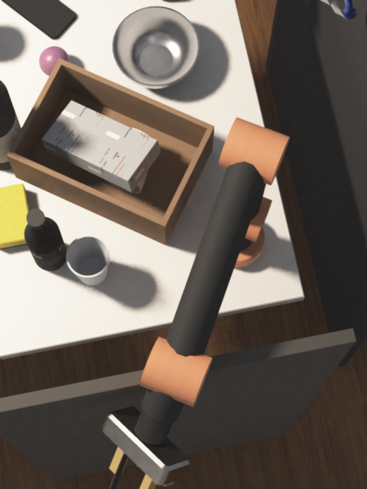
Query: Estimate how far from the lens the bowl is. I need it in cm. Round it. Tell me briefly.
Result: 224 centimetres or so.
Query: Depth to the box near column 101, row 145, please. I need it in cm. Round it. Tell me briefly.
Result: Approximately 206 centimetres.
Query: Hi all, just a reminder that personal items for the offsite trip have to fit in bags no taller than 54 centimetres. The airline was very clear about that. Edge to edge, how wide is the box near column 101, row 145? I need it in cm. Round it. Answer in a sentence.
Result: My estimate is 10 centimetres.
